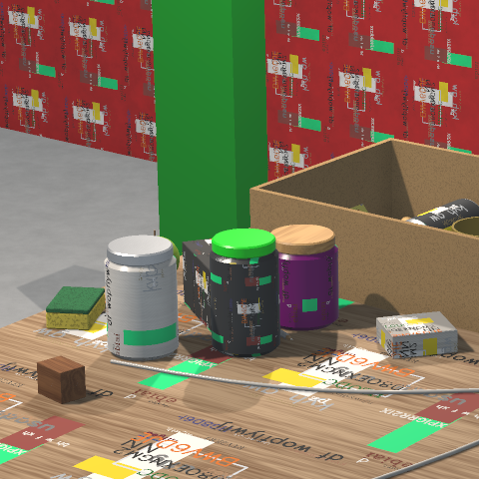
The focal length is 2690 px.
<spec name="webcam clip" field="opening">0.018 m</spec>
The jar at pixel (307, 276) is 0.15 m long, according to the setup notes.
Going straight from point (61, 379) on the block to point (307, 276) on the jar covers 0.42 m.
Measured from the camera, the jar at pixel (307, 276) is 3.72 m away.
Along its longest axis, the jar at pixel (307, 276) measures 0.15 m.
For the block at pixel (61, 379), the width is 0.06 m.
